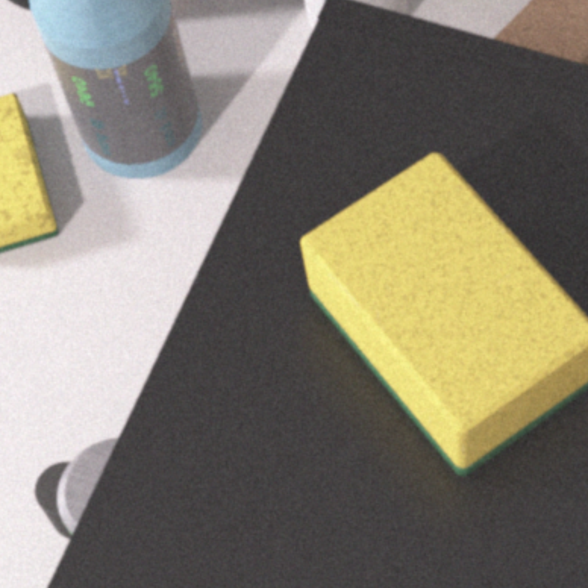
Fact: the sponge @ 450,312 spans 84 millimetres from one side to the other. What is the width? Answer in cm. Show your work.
True size ≈ 8.4 cm (your figure)
There's nothing to calculate: the width is 8.4 cm.
